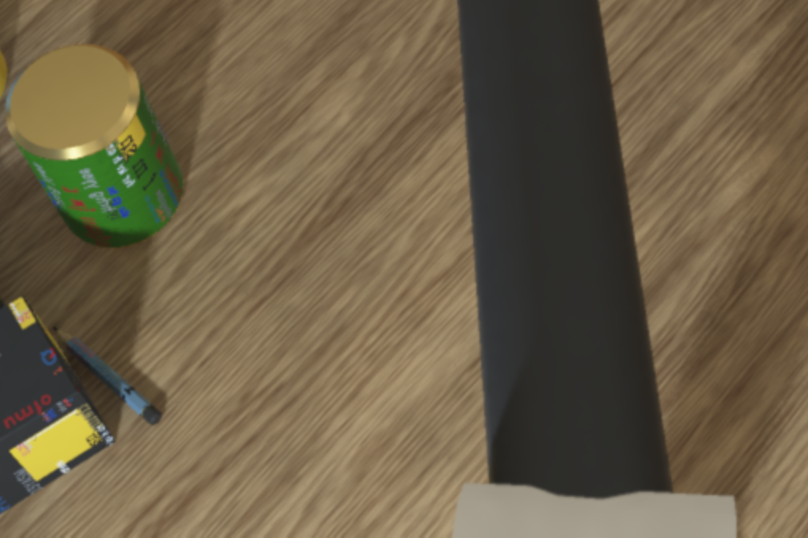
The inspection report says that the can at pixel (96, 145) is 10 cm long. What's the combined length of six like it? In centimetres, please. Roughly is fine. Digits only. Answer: 60
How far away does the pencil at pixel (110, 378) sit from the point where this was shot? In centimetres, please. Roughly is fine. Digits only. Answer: 74
